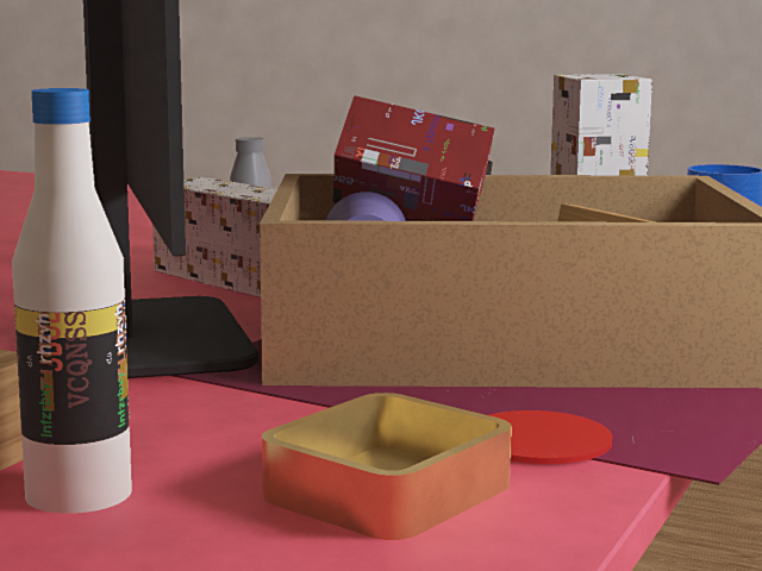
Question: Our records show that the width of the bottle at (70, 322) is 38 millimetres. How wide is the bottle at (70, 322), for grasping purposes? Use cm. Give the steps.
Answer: True size = 3.8 cm (given)
No estimate is needed, so the answer is 3.8 cm.
